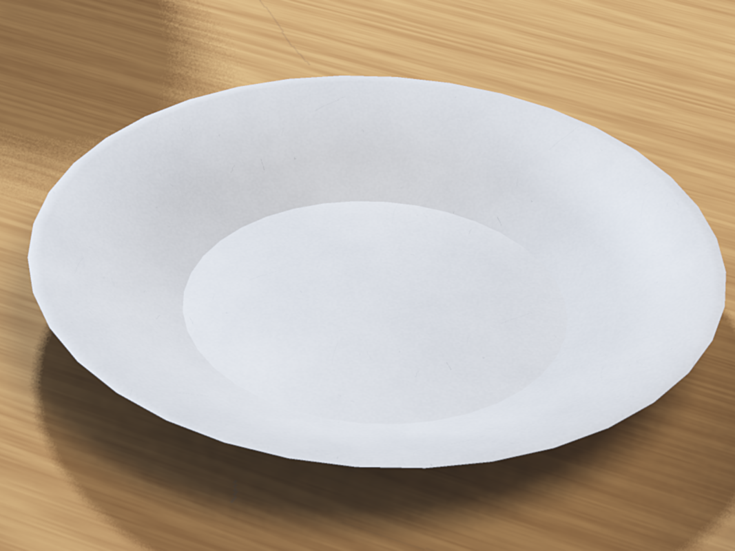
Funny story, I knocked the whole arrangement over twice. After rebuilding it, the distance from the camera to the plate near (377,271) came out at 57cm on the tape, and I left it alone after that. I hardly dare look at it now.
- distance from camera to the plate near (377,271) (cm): 57
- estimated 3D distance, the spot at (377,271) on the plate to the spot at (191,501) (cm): 9.4
